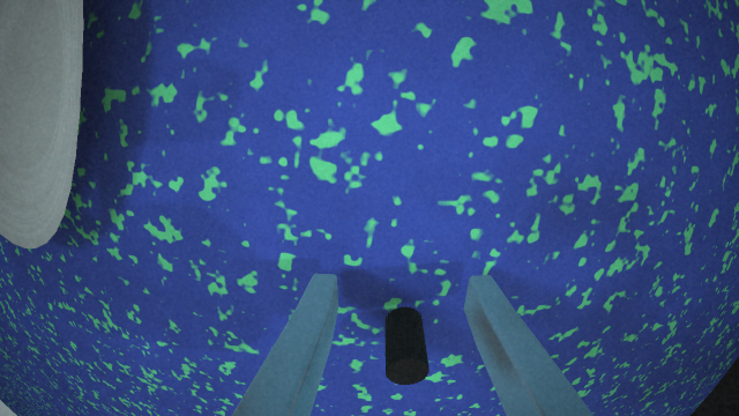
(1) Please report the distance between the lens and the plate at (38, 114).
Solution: 10 centimeters
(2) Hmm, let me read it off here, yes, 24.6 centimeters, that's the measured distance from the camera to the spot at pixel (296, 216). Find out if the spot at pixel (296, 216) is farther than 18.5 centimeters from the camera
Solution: yes
